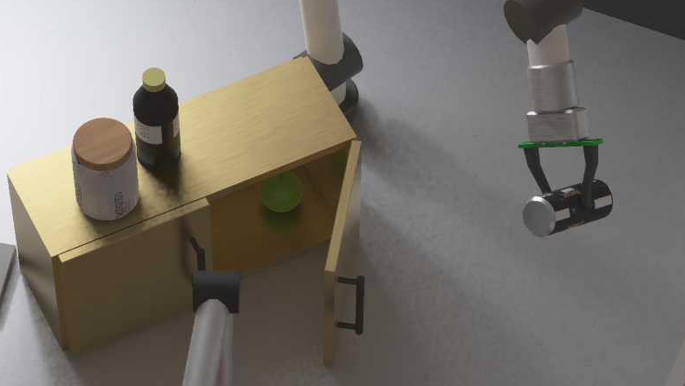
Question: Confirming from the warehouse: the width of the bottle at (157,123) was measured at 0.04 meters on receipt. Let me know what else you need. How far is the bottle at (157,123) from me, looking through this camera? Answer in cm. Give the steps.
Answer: True span ~ 4.0 cm (as stated)
Edges: (134, 121), (179, 118)
Span in pixels = sqrt((179 - 134)**2 + (121 - 118)**2) = 45 px
Focal length ~ 3010 px
Depth = focal length * true span / span in pixels = 3010 * 4.0 / 45 = 267.6 cm
